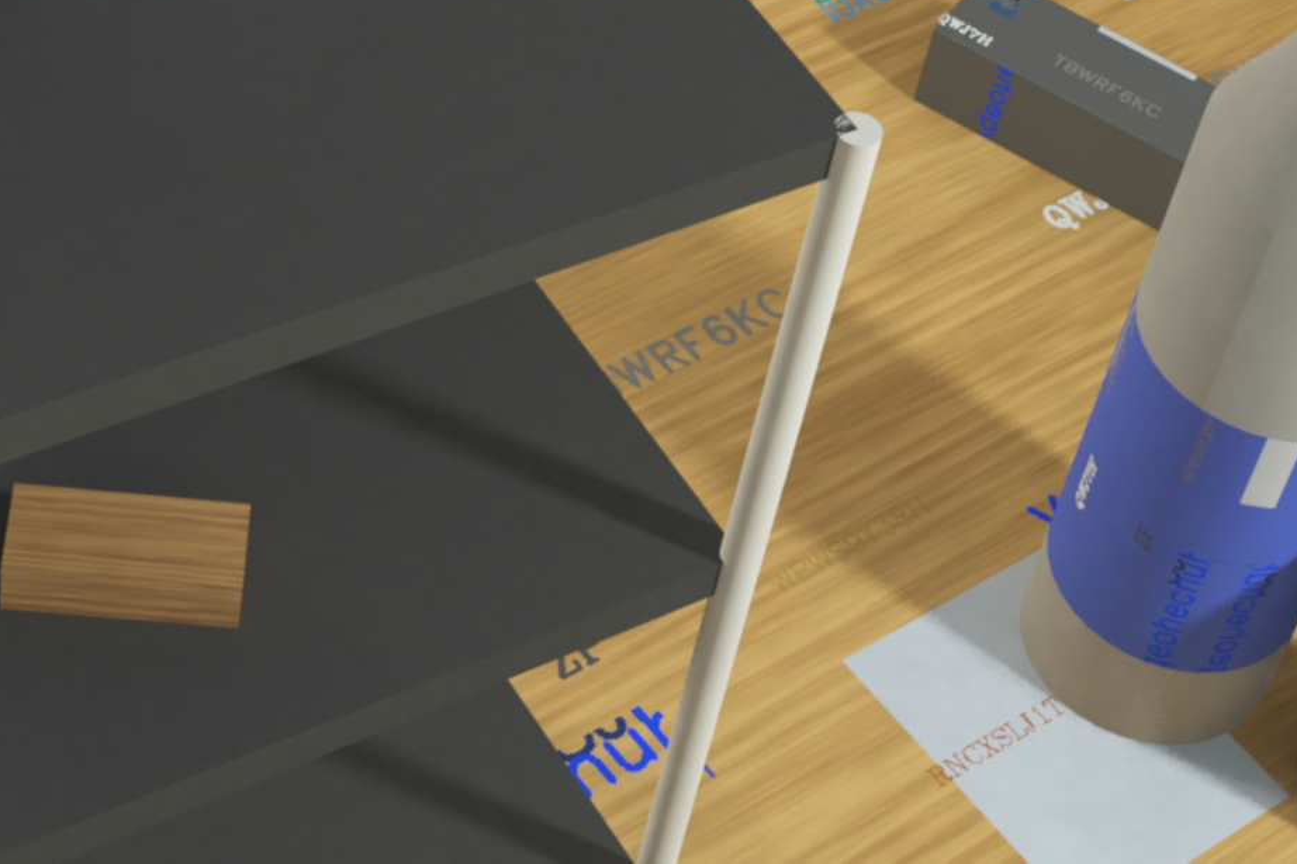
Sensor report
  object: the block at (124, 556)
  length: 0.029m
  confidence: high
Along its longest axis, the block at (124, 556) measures 0.029m.
